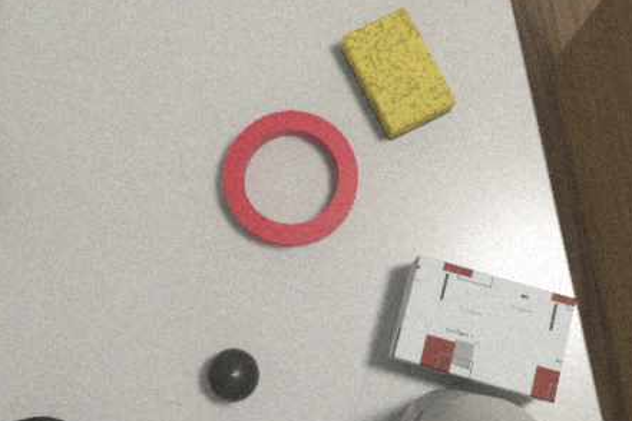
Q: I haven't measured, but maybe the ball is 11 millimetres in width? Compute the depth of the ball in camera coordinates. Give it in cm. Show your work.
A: Real size ≈ 3.8 cm
Opposite edges: (207, 375), (258, 375)
Apparent size = 258 - 207 = 51 px
Focal length ≈ 990 px
Distance = focal length × real size / apparent size = 990 × 3.8 / 51 = 73.8 cm
